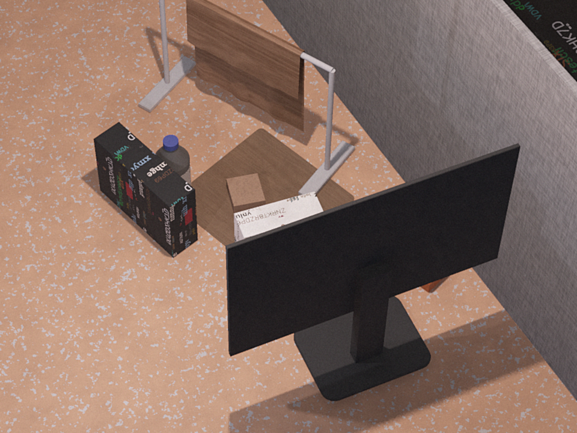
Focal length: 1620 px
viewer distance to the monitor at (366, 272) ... 277cm
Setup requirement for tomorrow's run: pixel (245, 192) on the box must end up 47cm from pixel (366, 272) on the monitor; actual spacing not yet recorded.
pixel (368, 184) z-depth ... 323cm
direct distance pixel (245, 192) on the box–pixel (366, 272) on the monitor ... 49cm
